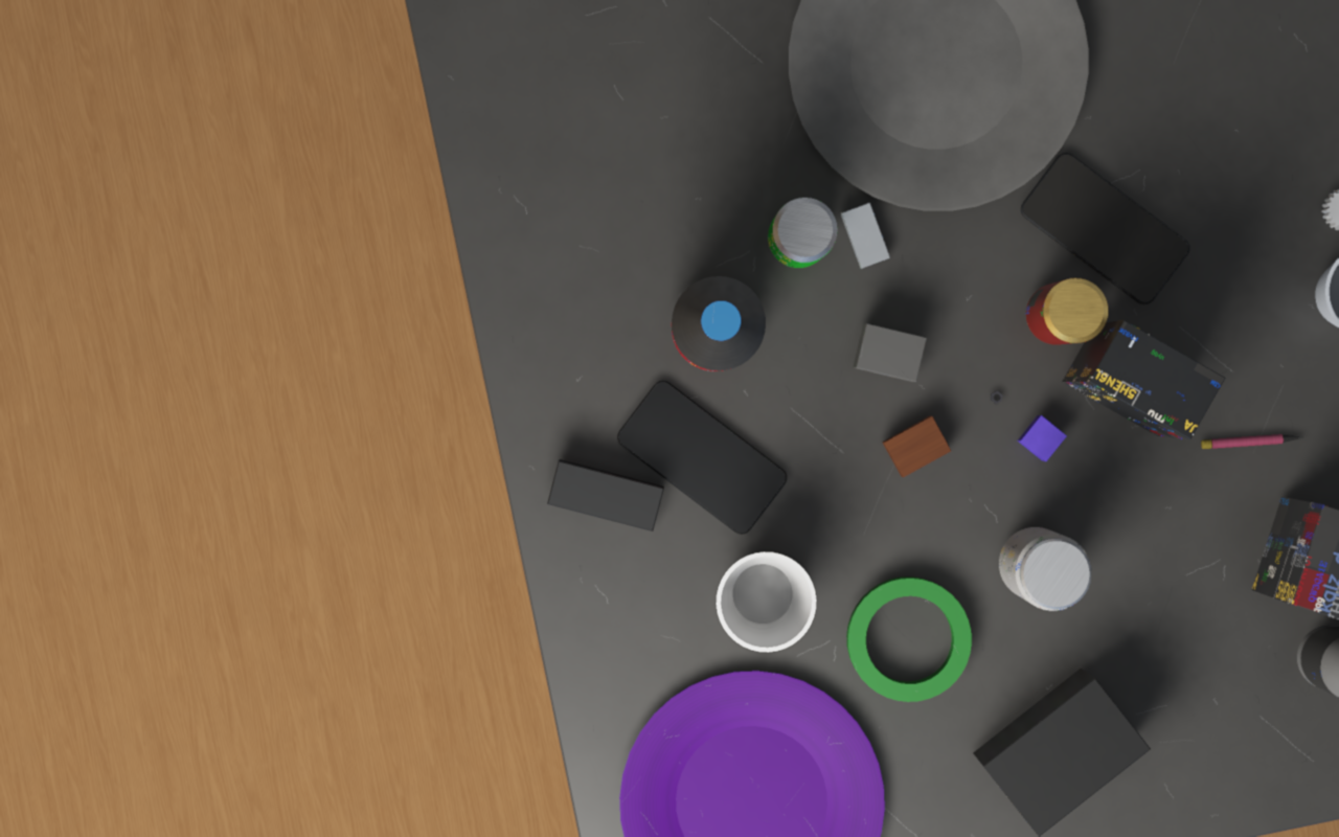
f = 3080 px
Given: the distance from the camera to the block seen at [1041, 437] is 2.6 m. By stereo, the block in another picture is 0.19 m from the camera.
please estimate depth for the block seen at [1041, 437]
2.6 m
